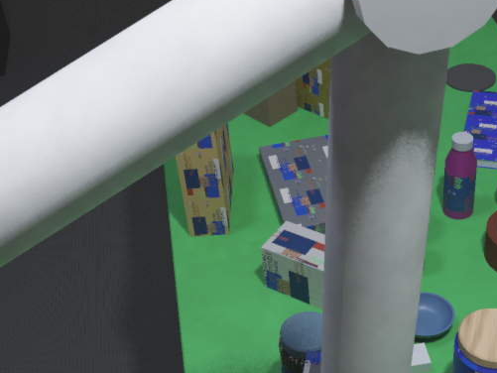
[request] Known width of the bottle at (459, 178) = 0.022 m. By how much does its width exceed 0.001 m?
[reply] That would be 0.021 m.
